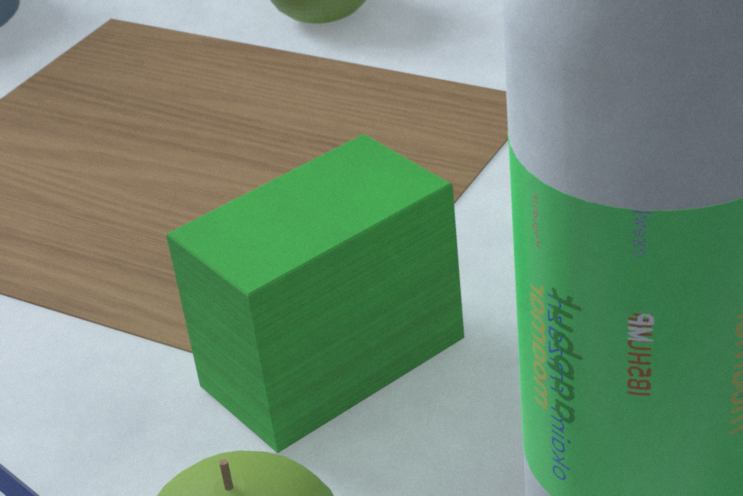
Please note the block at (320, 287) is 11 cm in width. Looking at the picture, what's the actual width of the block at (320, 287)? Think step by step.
Actual size ≈ 11.0 cm, as given
So the width is 11.0 cm.
